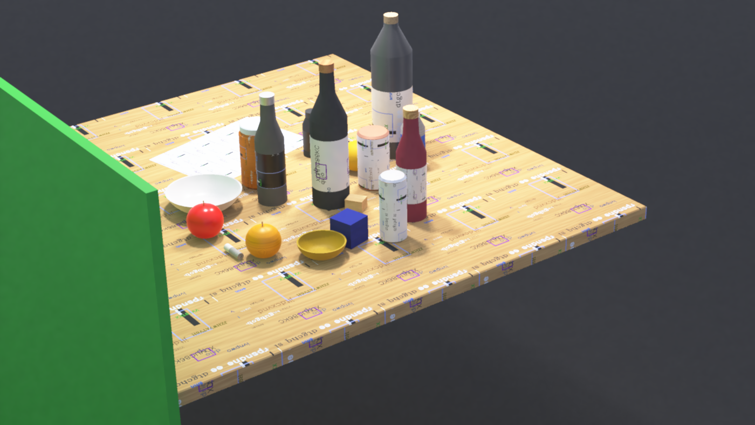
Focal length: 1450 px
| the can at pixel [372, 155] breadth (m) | 0.06 |
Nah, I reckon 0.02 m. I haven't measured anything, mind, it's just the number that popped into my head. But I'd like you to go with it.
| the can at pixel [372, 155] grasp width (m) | 0.06 |
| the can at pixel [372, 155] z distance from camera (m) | 2.94 |
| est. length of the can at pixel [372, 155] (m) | 0.13 |
